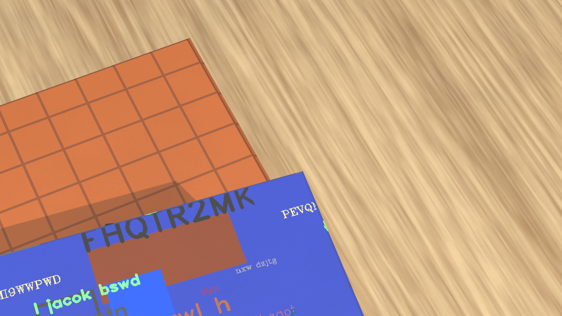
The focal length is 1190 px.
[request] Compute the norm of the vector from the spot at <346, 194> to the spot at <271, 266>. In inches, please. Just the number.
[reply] 34.3
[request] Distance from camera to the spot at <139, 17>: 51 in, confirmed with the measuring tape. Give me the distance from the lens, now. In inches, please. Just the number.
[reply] 51
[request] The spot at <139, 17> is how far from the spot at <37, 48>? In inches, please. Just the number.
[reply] 4.5
